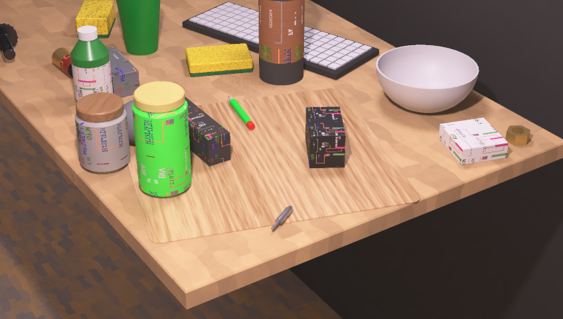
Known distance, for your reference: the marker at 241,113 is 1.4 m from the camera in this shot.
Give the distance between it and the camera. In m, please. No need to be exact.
1.4 m
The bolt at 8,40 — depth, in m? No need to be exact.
1.6 m
